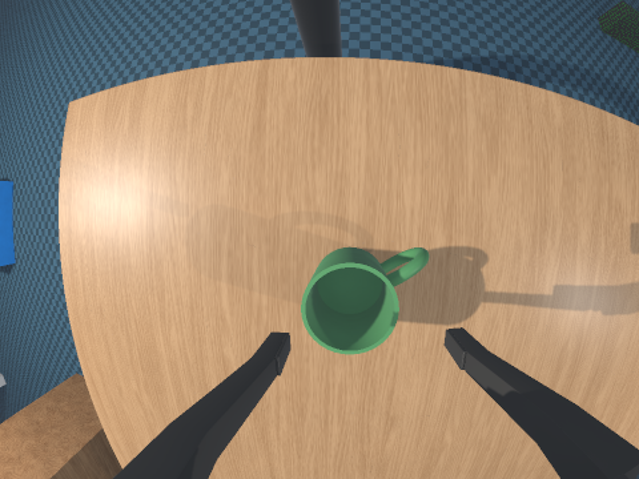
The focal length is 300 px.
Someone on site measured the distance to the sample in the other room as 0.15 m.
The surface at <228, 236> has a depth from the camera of 0.278 m.
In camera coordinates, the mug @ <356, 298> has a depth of 0.268 m.
